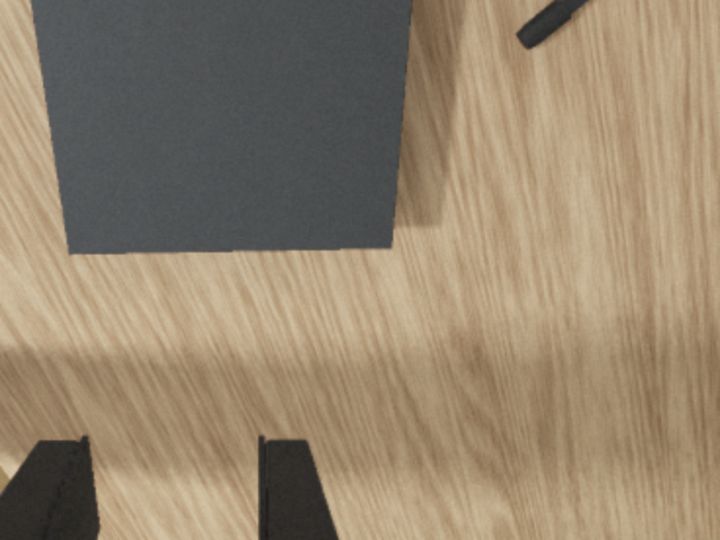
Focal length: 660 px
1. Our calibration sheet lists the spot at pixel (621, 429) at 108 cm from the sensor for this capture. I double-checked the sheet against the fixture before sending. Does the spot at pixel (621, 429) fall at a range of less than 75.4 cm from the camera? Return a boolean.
False
